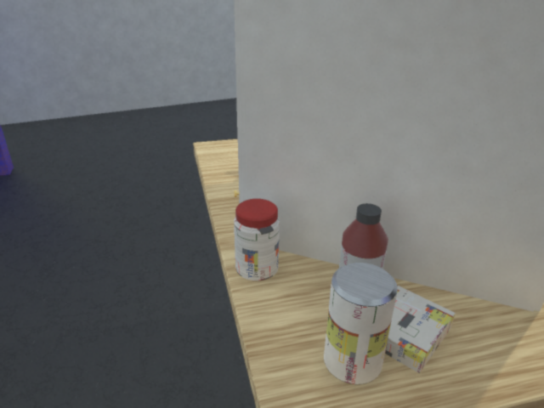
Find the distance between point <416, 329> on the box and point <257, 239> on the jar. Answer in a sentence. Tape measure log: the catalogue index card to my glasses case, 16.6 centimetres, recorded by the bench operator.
It's about 22.5 centimetres.
